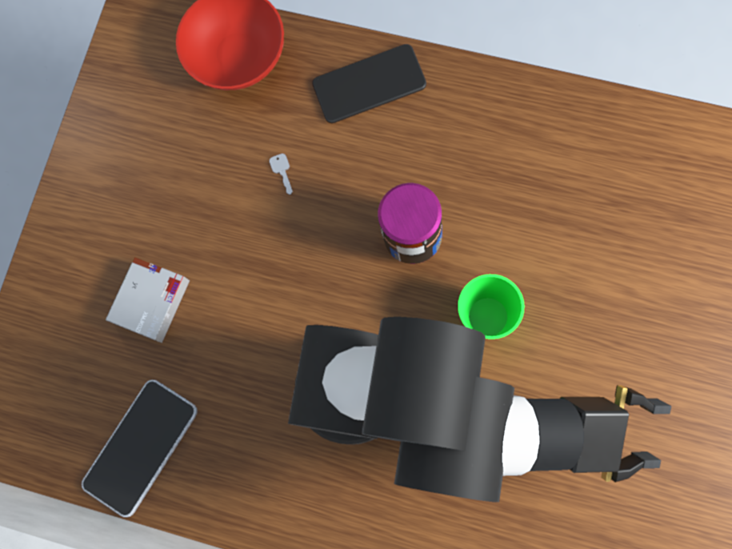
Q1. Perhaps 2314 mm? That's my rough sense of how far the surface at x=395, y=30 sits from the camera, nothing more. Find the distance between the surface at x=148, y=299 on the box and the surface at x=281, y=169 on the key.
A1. approx. 239 mm

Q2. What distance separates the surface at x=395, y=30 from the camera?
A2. approx. 1940 mm

